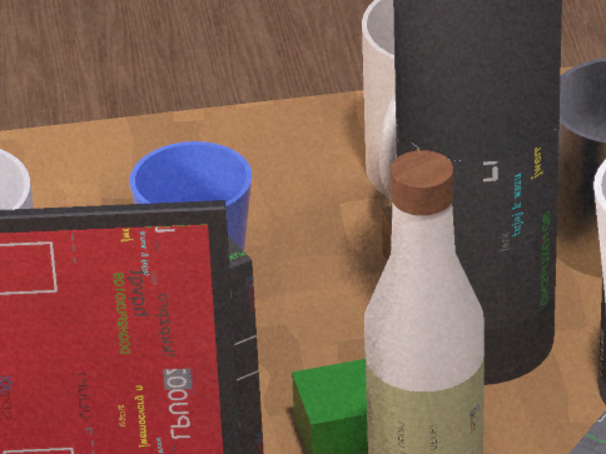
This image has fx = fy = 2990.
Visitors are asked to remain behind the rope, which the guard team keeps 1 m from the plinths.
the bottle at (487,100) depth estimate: 1.5 m
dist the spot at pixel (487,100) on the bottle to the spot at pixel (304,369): 0.2 m
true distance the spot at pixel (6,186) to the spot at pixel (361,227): 0.2 m
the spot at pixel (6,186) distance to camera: 1.7 m
